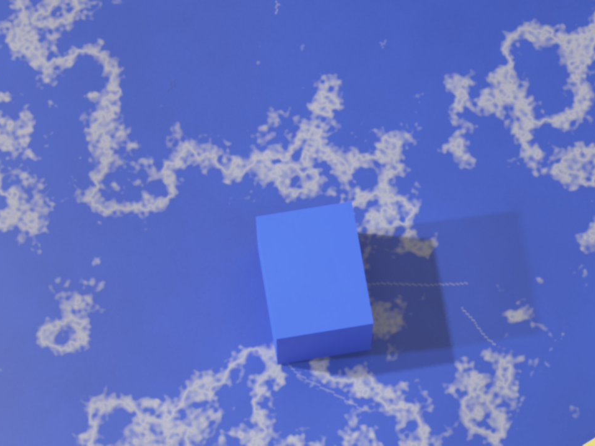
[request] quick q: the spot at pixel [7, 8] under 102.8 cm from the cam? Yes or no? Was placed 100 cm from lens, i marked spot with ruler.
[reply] Yes
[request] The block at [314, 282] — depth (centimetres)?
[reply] 93 cm
